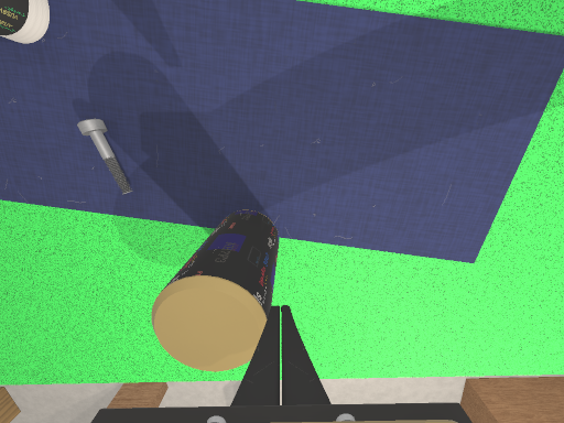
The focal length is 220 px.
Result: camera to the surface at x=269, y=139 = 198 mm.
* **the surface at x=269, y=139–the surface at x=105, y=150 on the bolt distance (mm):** 147
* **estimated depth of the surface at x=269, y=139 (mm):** 198
